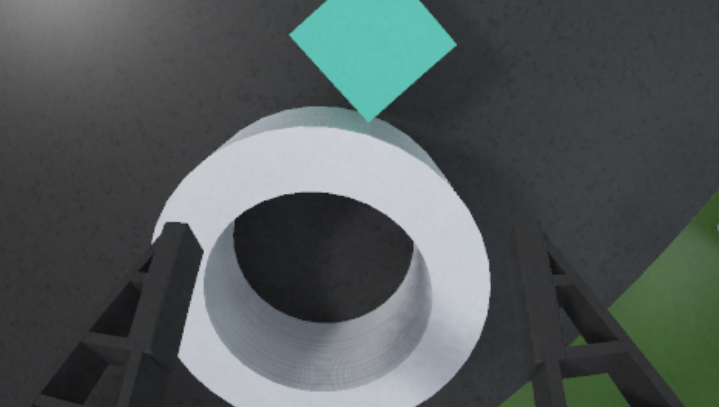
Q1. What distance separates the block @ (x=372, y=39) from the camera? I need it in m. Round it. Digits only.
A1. 0.14

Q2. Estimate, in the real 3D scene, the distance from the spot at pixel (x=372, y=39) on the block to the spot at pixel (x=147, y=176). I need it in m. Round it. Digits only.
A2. 0.11

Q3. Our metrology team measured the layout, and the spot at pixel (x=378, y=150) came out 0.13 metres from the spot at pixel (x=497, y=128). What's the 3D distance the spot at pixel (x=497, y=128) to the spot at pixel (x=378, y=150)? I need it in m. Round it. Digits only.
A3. 0.13

